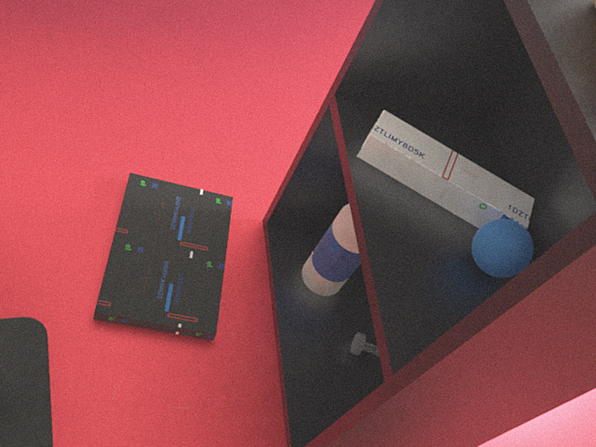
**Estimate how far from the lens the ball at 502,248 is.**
~582 millimetres

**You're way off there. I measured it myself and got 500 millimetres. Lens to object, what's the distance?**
500 millimetres

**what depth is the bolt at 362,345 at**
~695 millimetres

